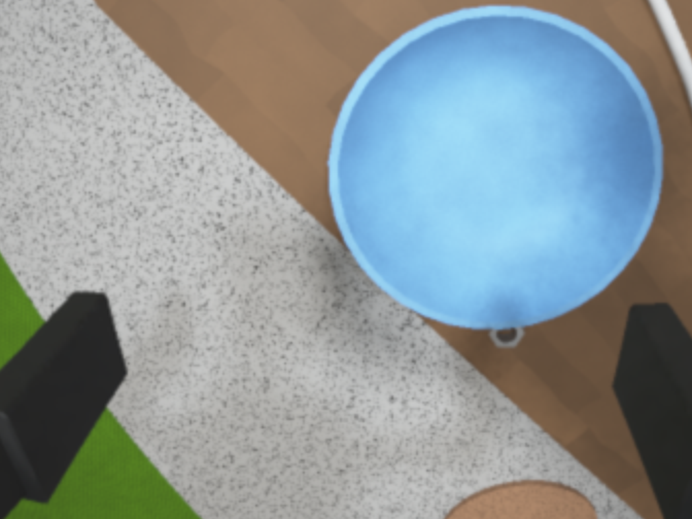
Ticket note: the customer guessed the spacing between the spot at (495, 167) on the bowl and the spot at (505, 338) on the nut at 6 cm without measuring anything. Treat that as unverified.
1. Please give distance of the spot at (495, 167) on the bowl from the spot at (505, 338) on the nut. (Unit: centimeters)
It comes to 7.4 cm.
